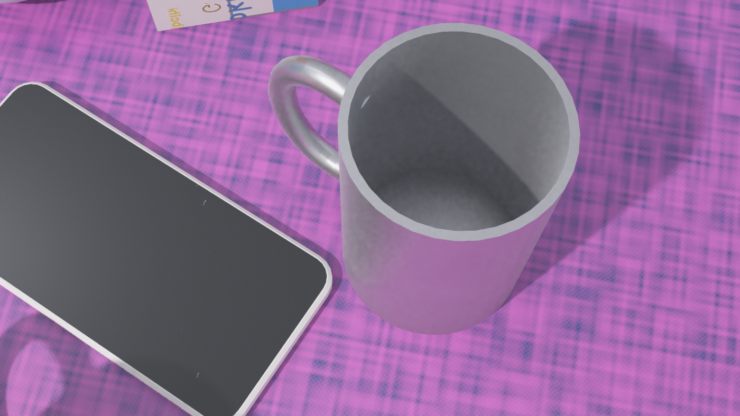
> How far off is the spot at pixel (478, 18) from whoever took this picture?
424 millimeters
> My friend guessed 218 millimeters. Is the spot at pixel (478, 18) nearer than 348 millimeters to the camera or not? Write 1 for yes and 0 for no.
0
